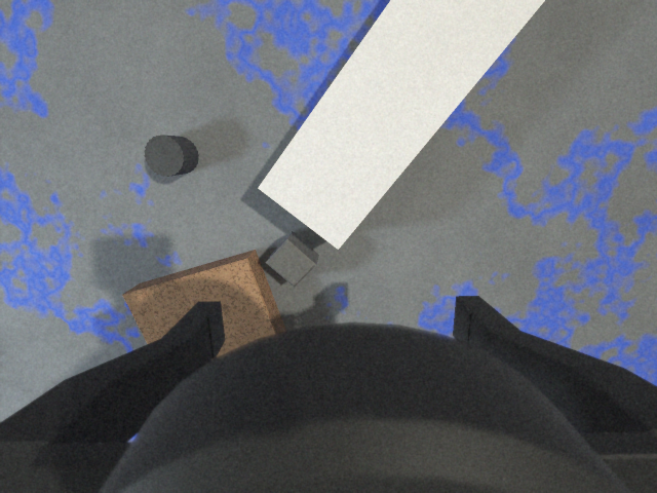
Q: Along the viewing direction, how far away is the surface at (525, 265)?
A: Roughly 9 inches from the viewpoint.
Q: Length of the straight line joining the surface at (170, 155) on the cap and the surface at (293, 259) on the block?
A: Estimated: 3.7 inches.
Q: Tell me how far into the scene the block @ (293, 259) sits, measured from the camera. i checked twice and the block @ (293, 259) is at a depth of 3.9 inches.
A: It's 3.9 inches.
